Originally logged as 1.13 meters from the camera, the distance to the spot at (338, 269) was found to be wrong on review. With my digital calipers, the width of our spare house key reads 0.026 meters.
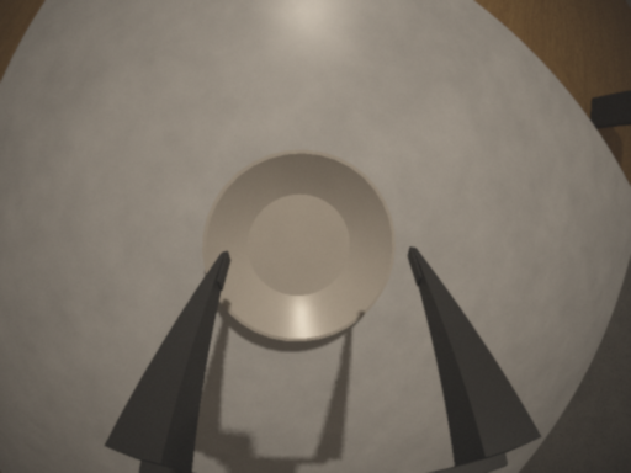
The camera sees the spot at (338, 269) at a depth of 0.254 meters.
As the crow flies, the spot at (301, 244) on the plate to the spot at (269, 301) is 0.055 meters.
